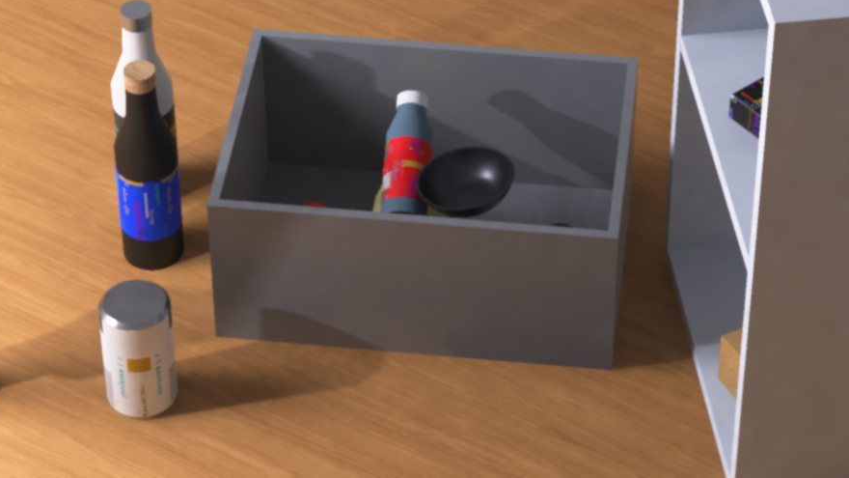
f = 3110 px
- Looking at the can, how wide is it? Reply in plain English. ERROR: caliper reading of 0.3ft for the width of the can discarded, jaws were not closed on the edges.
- The true width of the can is 0.2ft.
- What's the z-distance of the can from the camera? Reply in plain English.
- The distance between the lens and the can is 9.3ft.
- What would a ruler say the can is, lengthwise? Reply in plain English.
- Along its longest axis, the can measures 0.4ft.
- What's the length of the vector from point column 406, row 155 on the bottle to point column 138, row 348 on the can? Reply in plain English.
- Going straight from point column 406, row 155 on the bottle to point column 138, row 348 on the can covers 1.1ft.
